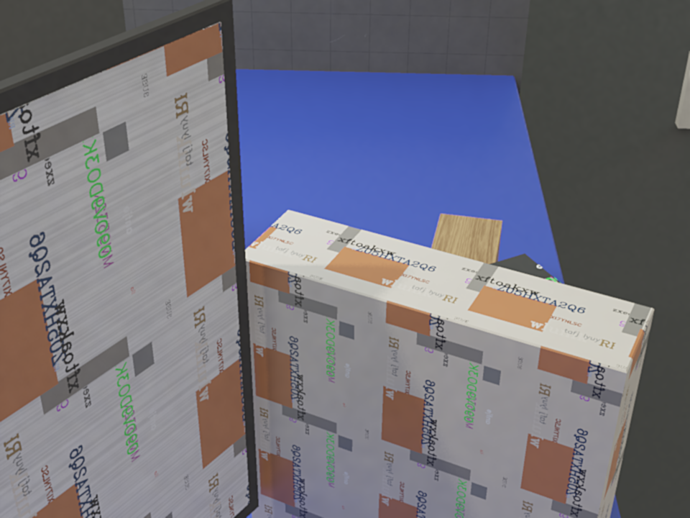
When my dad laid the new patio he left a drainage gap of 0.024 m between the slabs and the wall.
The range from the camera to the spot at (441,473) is 0.572 m.
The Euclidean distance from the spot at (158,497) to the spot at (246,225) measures 0.591 m.
